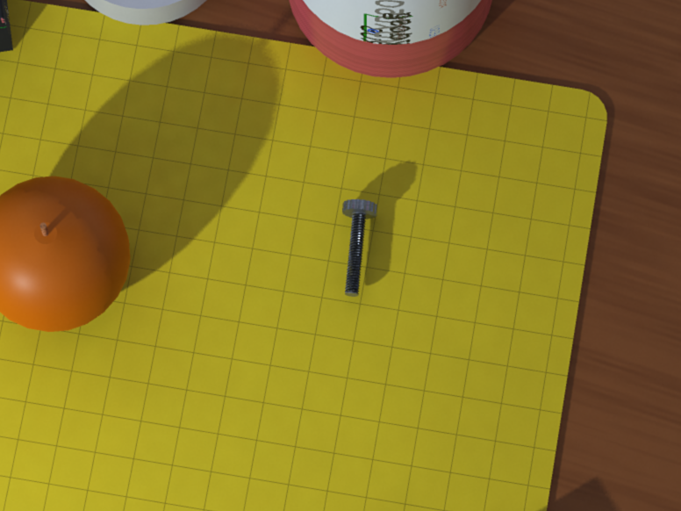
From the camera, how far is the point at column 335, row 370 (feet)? 4.2
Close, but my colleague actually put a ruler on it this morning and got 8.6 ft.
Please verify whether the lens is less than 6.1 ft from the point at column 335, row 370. no
